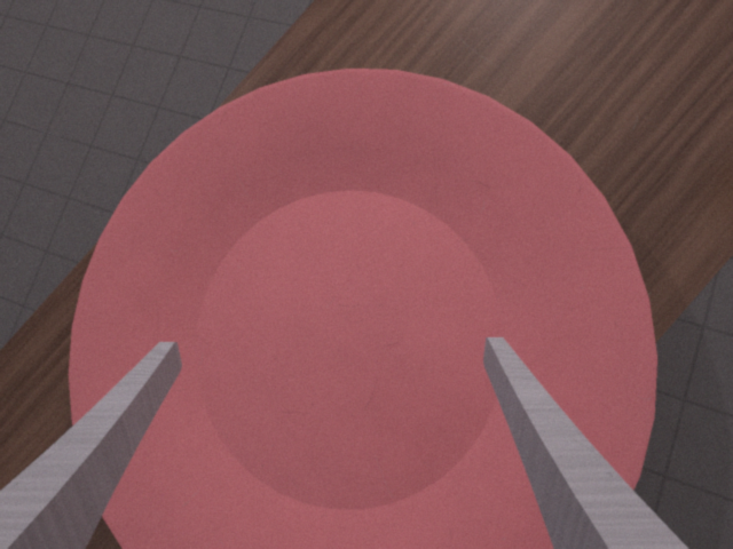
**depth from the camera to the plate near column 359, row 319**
220 millimeters

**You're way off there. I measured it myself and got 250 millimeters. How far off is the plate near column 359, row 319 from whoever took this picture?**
250 millimeters

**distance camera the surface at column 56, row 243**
296 millimeters

